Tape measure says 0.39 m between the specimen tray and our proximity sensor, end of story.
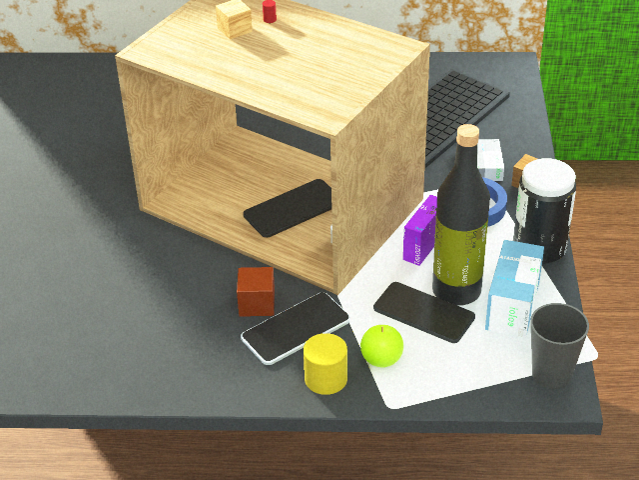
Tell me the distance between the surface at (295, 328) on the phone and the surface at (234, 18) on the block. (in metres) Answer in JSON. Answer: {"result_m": 0.48}
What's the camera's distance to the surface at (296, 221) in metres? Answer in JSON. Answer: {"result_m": 1.97}
